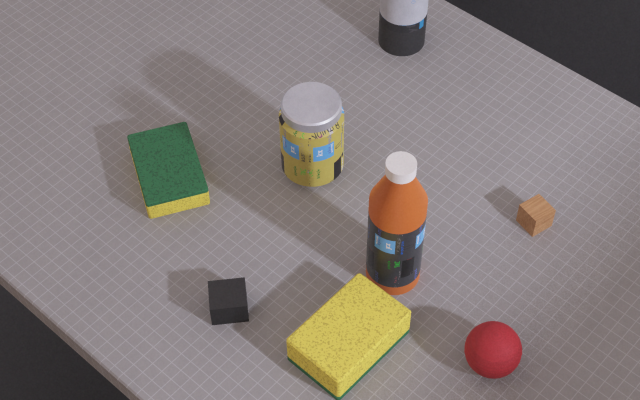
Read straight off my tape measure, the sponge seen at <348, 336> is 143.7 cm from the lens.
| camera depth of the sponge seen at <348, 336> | 143.7 cm |
